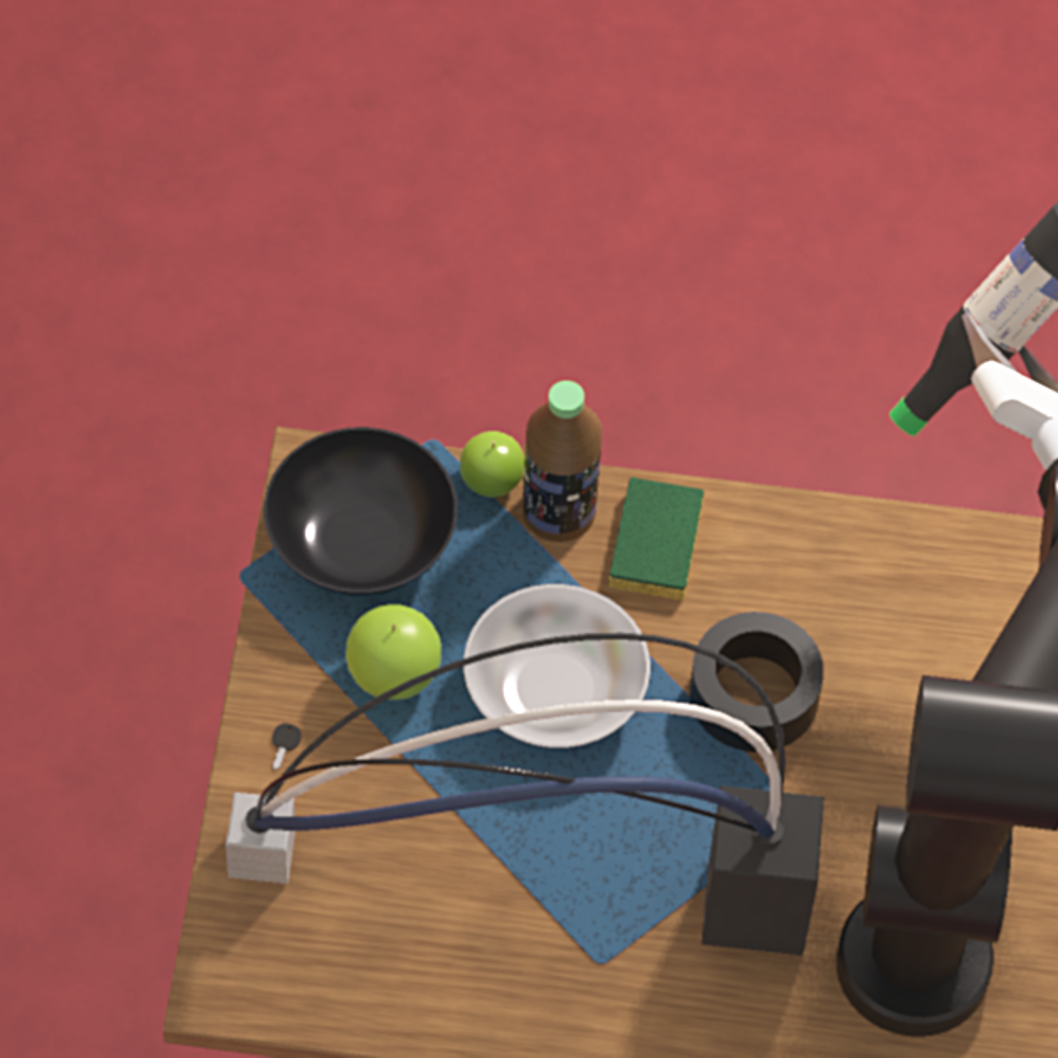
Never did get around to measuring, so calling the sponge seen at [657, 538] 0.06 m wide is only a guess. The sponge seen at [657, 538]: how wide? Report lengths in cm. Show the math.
Distance from the camera ≈ 357.6 cm
Edge pixels: (618, 531), (694, 545)
Size in the image = √((694 − 618)² + (545 − 531)²) = 77 px
Focal length ≈ 3980 px
Physical size = distance from the camera × size in the image ÷ focal length = 357.6 × 77 ÷ 3980 = 6.9 cm
